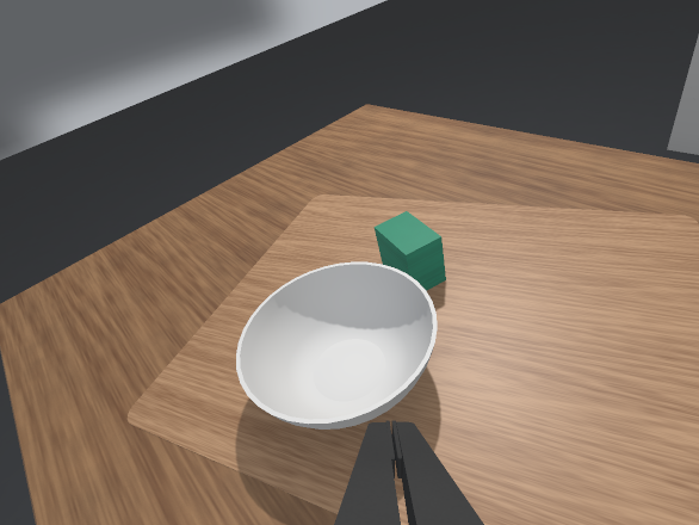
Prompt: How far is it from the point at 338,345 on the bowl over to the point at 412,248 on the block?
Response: 103mm

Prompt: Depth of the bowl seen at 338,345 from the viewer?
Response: 355mm

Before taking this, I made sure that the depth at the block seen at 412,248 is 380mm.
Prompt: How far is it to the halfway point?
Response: 190mm

